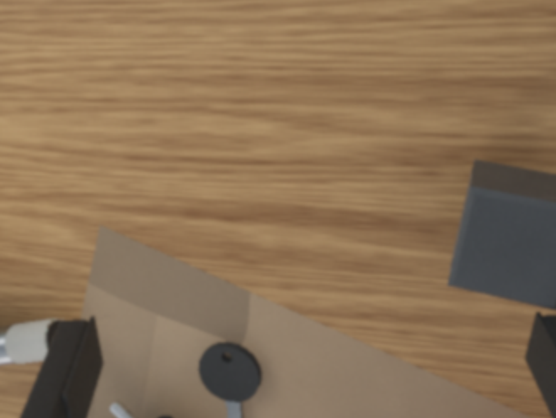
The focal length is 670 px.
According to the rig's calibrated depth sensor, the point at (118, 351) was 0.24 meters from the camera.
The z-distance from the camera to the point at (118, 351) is 0.24 meters.
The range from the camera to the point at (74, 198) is 0.22 meters.
